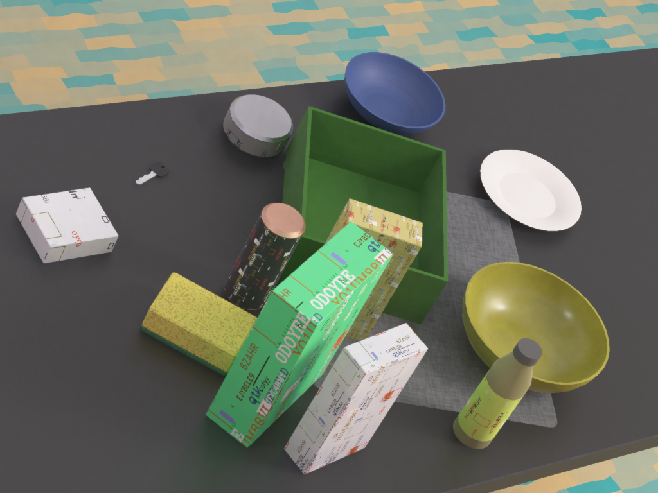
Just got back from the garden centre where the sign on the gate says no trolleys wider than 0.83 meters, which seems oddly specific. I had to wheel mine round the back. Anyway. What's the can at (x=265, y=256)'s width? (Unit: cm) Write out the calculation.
Distance ≈ 217.1 cm
Edge pixels: (244, 246), (285, 267)
Apparent size = √((285 - 244)² + (267 - 246)²) = 46 px
Focal length ≈ 1910 px
True size = distance × apparent size / focal length = 217.1 × 46 / 1910 = 5.2 cm
